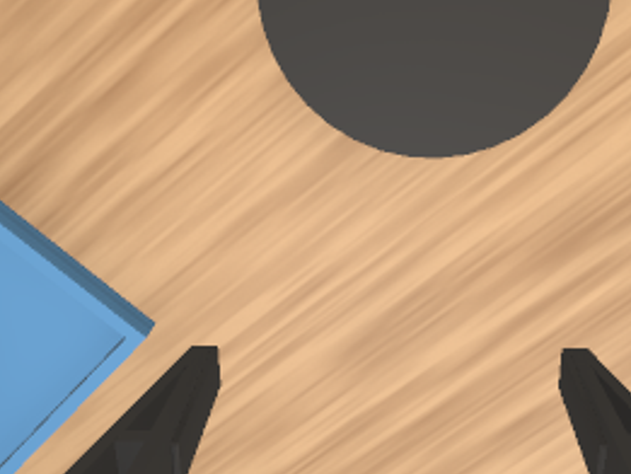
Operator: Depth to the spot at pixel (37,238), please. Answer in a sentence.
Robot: Relative to the camera, the spot at pixel (37,238) sits at a depth of 25.9 cm.
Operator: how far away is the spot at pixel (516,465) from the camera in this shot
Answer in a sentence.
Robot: The spot at pixel (516,465) has a depth from the camera of 27.9 cm.
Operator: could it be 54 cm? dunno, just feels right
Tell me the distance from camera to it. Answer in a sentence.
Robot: The camera depth at the spot at pixel (516,465) is 27.9 cm.
